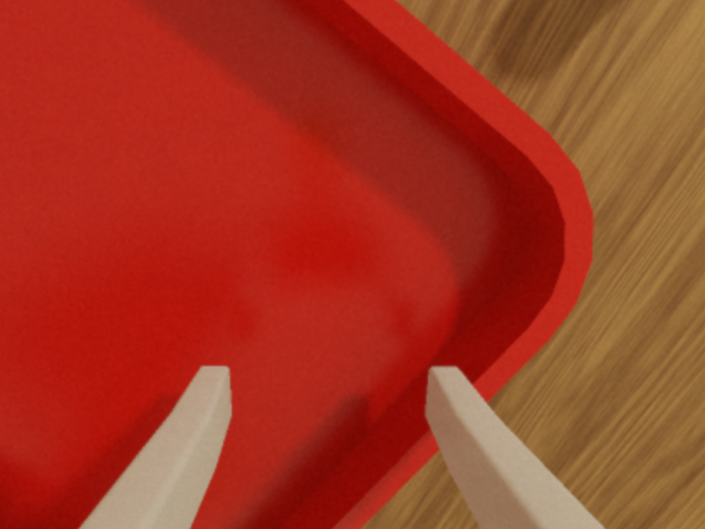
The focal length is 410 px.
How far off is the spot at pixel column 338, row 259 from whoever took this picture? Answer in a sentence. Seen from the camera, the spot at pixel column 338, row 259 lies at a depth of 14.7 cm.
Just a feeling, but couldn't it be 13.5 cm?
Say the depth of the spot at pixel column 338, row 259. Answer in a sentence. The z-distance from the camera to the spot at pixel column 338, row 259 is 14.7 cm.
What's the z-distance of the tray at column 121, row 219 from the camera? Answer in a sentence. The tray at column 121, row 219 sits 13.5 cm from the camera.
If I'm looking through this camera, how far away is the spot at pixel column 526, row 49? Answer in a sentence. Seen from the camera, the spot at pixel column 526, row 49 lies at a depth of 13.7 cm.
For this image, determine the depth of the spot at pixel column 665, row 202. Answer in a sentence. The spot at pixel column 665, row 202 has a depth from the camera of 15.5 cm.
